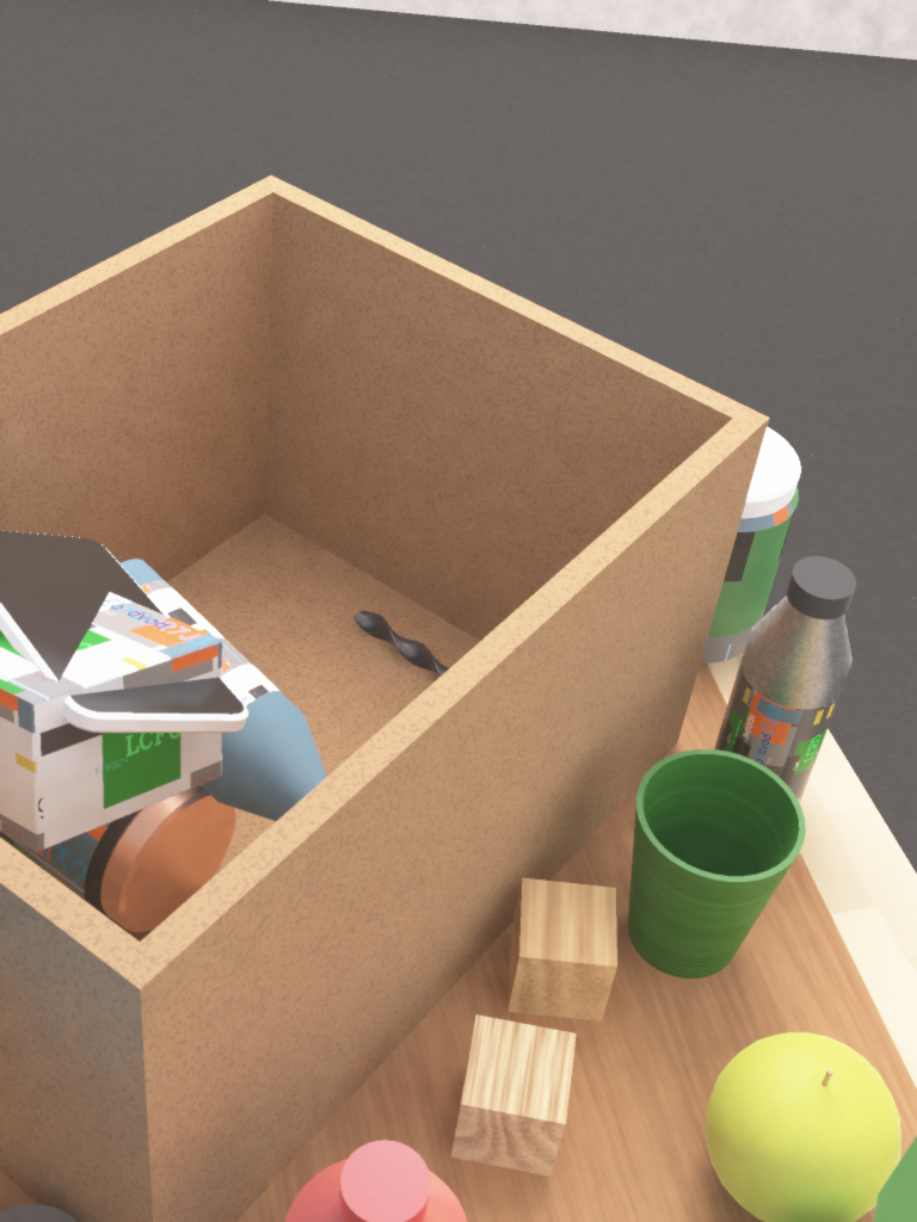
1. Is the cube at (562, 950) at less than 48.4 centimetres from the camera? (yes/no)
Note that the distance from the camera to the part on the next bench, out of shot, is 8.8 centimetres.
No.
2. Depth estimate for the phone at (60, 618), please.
The depth at the phone at (60, 618) is 66.2 centimetres.
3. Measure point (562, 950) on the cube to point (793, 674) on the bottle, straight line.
The vector from point (562, 950) on the cube to point (793, 674) on the bottle has a length of 17.2 centimetres.
